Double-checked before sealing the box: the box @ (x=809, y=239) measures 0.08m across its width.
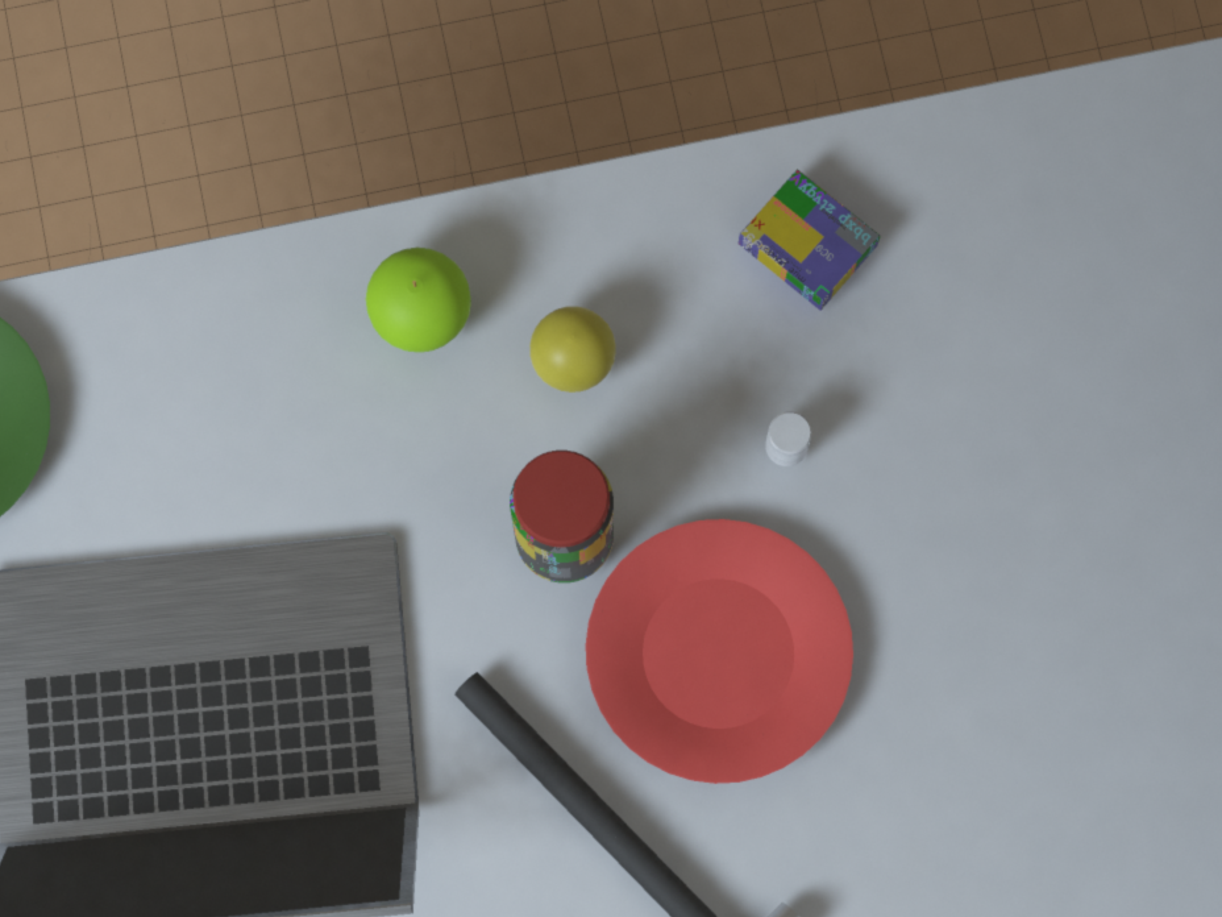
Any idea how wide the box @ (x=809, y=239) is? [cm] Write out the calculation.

Actual size = 8.0 cm (your figure)
No estimate is needed, so the answer is 8.0 cm.
